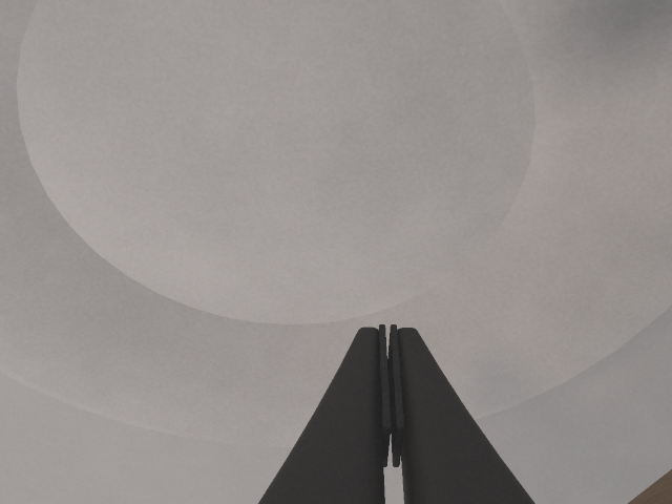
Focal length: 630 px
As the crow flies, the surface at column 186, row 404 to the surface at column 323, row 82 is 9.7 cm.
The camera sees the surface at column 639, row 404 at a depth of 19.2 cm.
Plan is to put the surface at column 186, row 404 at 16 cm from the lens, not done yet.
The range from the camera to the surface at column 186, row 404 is 16.8 cm.
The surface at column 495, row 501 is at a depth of 7.5 cm.
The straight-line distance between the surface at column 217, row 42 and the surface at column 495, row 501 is 8.4 cm.
